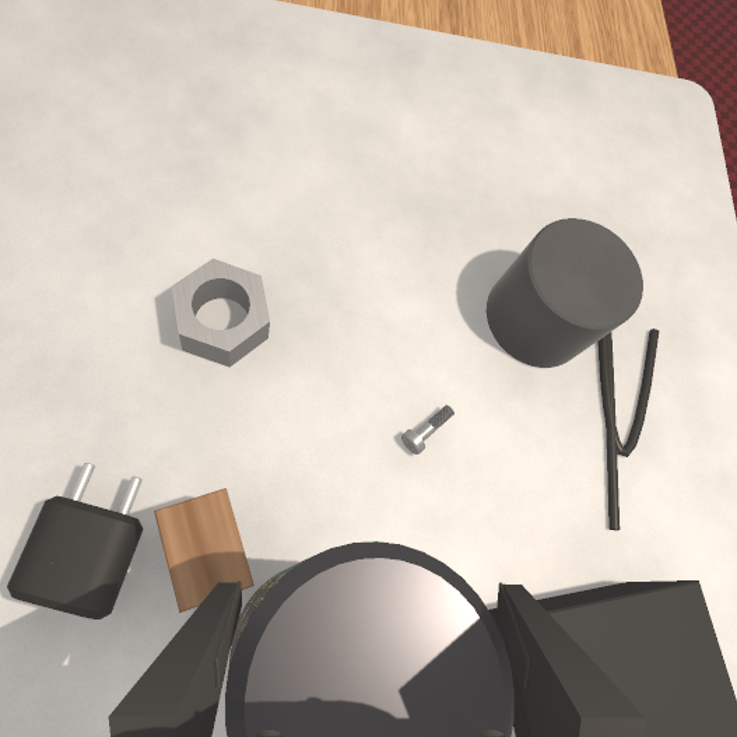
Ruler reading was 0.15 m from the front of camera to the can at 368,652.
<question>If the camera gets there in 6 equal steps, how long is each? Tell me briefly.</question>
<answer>Going by the figure you gave, it's 0.025 m.</answer>
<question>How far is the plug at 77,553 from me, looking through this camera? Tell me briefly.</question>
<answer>That's 0.242 m.</answer>
